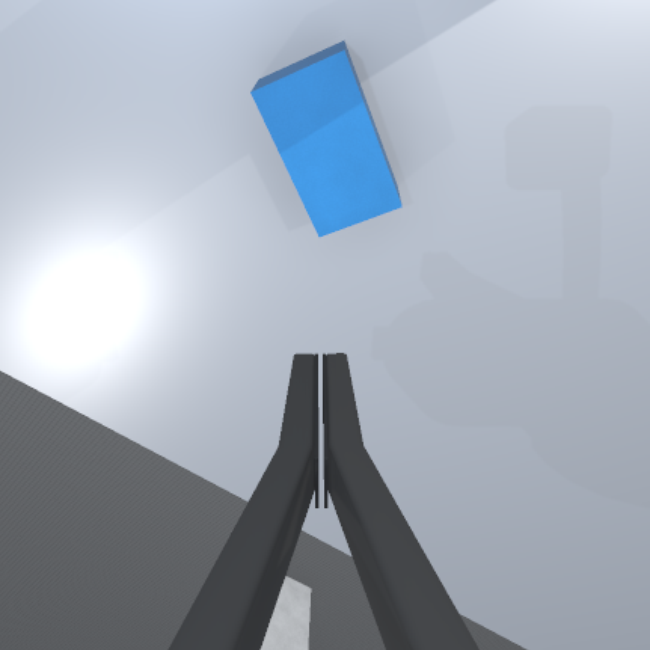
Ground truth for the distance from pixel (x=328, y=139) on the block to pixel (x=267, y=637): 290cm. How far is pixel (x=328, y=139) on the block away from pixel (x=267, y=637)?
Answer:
290cm
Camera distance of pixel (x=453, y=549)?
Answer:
61.8cm
